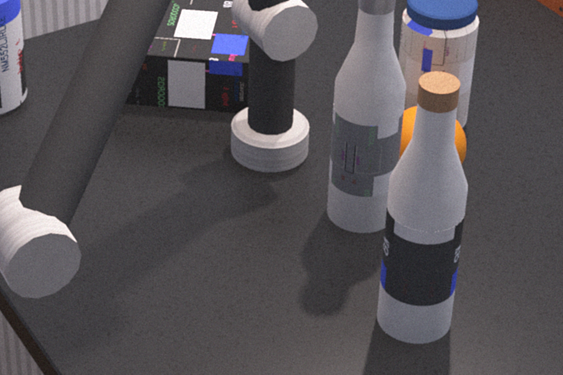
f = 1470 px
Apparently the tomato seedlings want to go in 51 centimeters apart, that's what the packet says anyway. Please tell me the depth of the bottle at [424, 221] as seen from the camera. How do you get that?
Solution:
True size ≈ 5.9 cm
Edge pixels: (387, 203), (464, 211)
Size in pixels = √((464 − 387)² + (211 − 203)²) = 77 px
Depth = focal length × true size / size in pixels = 1470 × 5.9 / 77 = 112.6 cm
